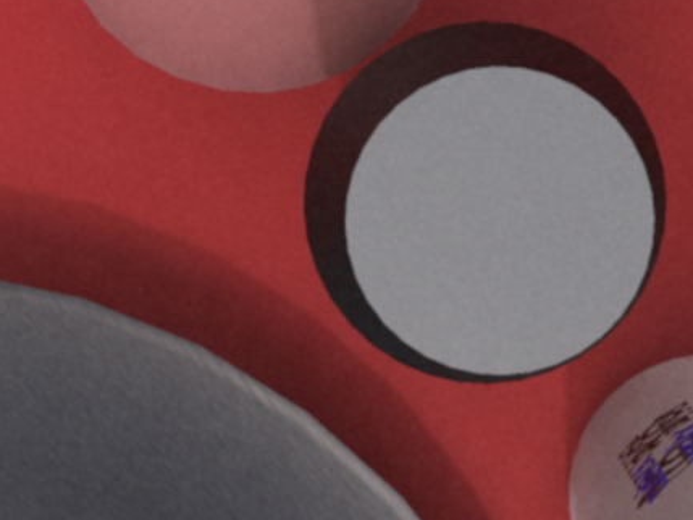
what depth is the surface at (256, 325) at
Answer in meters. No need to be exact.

approx. 0.3 m

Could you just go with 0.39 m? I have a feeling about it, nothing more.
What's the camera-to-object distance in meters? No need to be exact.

approx. 0.3 m

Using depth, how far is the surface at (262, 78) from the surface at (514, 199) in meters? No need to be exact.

approx. 0.11 m

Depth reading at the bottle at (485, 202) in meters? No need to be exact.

approx. 0.15 m

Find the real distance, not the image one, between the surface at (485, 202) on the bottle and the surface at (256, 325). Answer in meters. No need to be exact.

approx. 0.15 m

